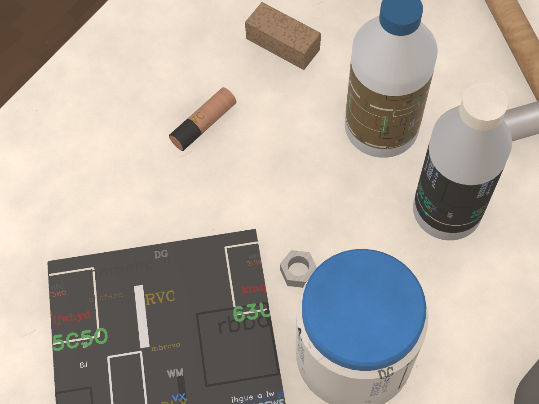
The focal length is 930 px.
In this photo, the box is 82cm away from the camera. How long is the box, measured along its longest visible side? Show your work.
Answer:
Distance = 82.0 cm (as stated)
Opposite edges: (249, 17), (316, 53)
Size in pixels = √((316 − 249)² + (53 − 17)²) = 76 px
Physical size = distance × size in pixels / focal length = 82.0 × 76 / 930 = 6.7 cm
